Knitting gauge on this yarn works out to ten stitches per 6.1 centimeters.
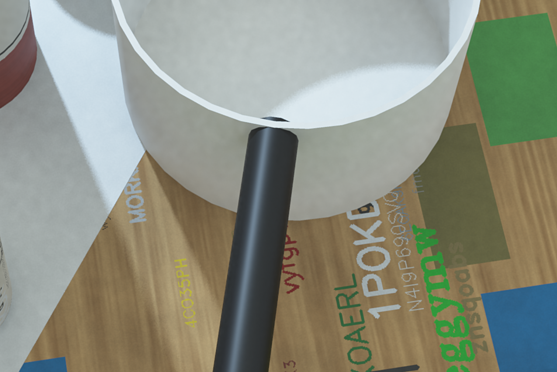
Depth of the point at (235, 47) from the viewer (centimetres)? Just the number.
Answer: 91.9
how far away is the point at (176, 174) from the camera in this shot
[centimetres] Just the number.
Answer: 88.1
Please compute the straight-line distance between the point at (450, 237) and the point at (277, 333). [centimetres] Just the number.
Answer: 9.7
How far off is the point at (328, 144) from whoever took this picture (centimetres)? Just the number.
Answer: 81.2
